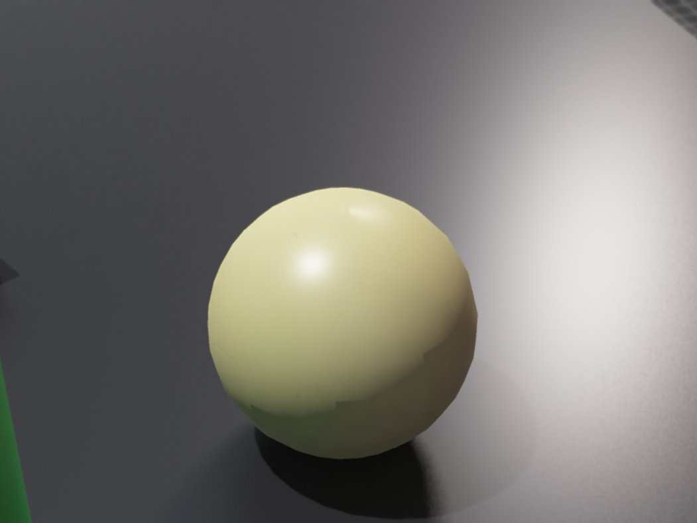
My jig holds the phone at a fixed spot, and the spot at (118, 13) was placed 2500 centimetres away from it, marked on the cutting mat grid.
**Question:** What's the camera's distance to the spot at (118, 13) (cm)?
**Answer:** It looks closer to 39.1 centimetres, so I'd double-check that 2500 centimetres.

